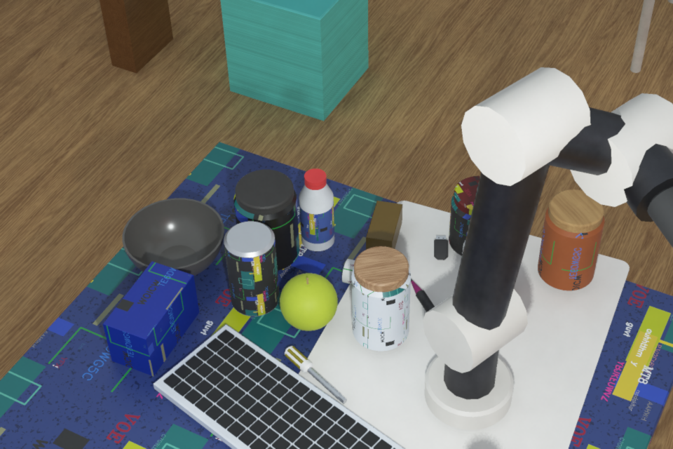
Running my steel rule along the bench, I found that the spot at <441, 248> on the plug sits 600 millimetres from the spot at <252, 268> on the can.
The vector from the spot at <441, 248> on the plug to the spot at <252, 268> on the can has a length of 600 millimetres.
